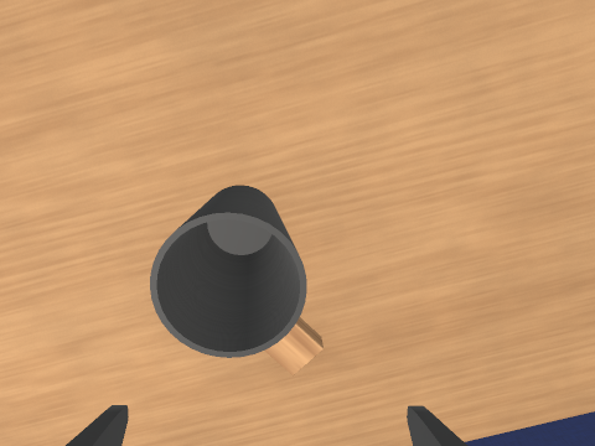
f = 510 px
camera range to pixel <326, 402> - 14.2 in.
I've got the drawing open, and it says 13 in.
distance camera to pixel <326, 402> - 13 in.
